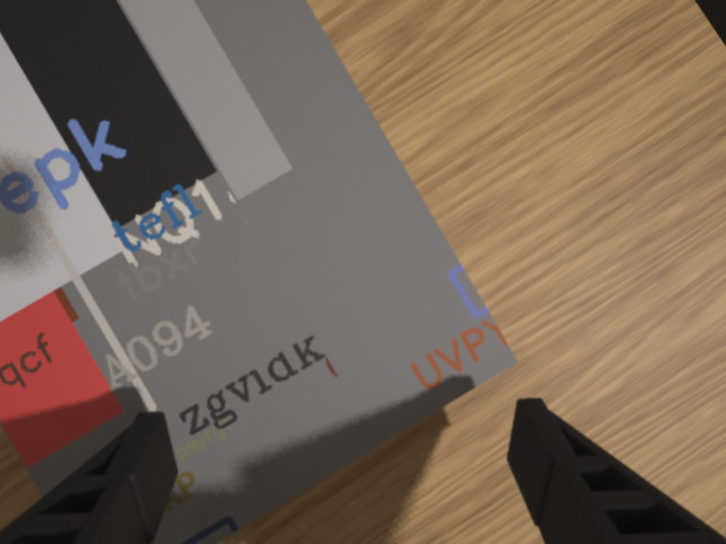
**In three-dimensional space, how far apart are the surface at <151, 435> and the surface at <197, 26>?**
My estimate is 9.8 centimetres.

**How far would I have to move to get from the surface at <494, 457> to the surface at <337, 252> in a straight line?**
Roughly 7.3 centimetres in a straight line.

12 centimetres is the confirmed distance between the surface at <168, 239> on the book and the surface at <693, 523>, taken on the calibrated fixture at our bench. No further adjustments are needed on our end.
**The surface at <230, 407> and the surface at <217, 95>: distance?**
7.9 centimetres

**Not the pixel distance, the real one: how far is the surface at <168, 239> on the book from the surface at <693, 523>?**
I get 12 centimetres.

